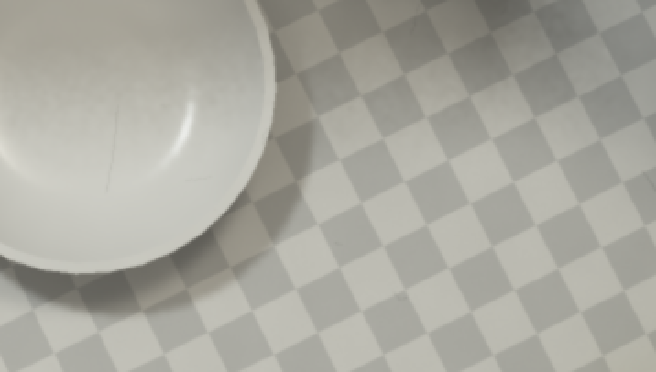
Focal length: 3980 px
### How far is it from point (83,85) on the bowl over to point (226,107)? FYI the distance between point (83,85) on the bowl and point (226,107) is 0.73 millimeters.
That 0.73 millimeters doesn't fit this picture. I'd estimate 41 millimeters.

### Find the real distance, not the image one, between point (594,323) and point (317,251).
~80 millimeters

